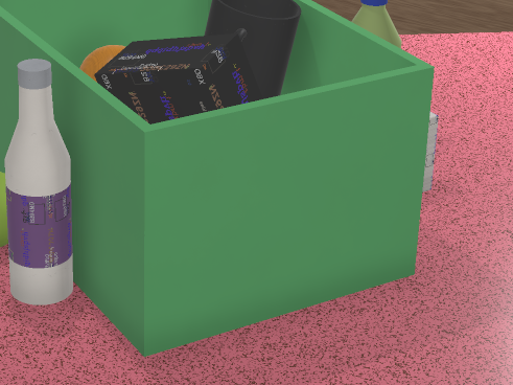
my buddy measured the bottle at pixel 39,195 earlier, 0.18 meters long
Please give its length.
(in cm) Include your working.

Actual size = 18.0 cm, as given
There's nothing to calculate: the length is 18.0 cm.
